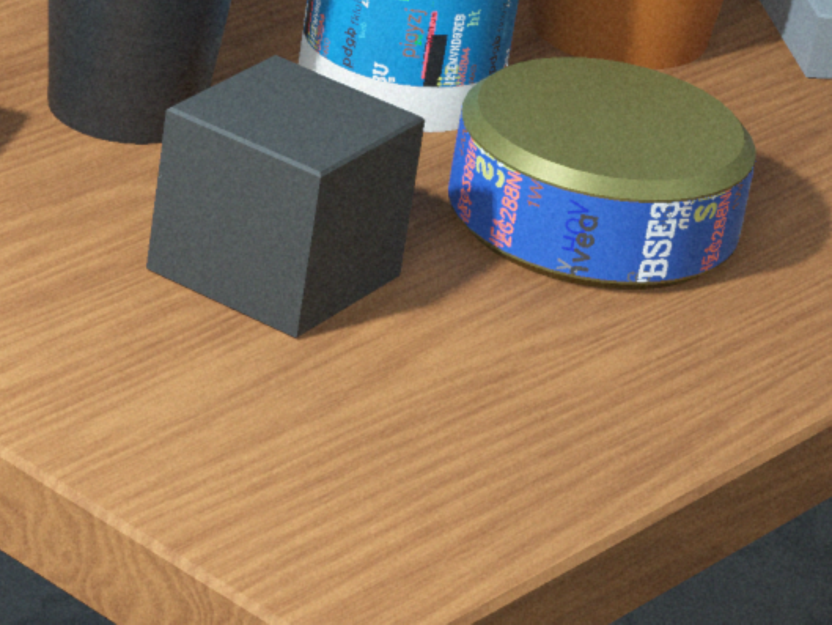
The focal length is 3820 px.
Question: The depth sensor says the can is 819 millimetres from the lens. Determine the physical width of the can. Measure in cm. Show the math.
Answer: Depth = 81.9 cm (as stated)
Endpoints: (454, 149), (747, 198)
Apparent size = √((747 - 454)² + (198 - 149)²) = 297 px
Real size = depth · apparent size / focal length = 81.9 · 297 / 3820 = 6.4 cm
